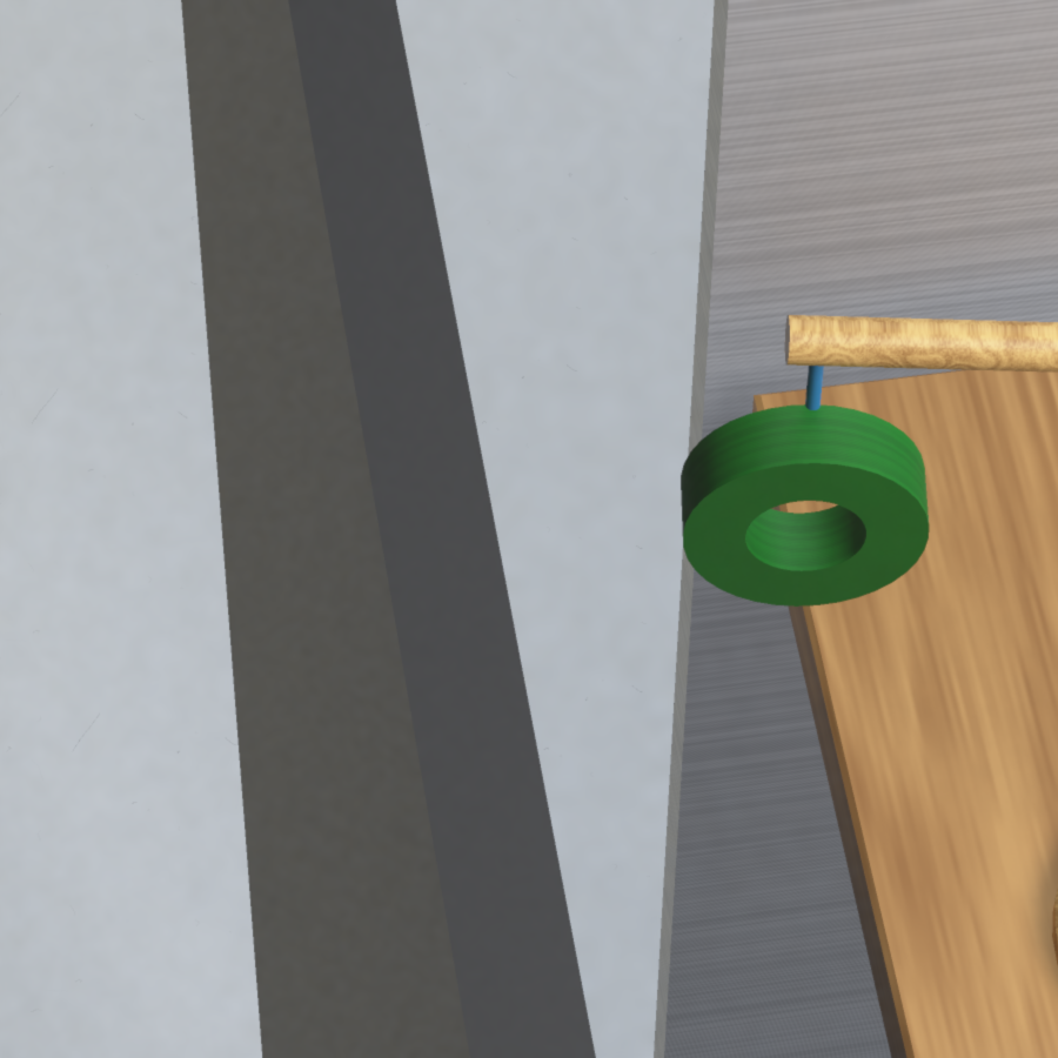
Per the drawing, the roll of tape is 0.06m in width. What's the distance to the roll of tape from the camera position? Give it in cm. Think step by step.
True span = 6.0 cm (given)
Opposite edges: (682, 510), (927, 500)
Span in the image = sqrt((927 - 682)^2 + (510 - 500)^2) = 245 px
Focal length: about 4830 px
Distance from the camera = focal length * true span / span in the image = 4830 * 6.0 / 245 = 118.3 cm
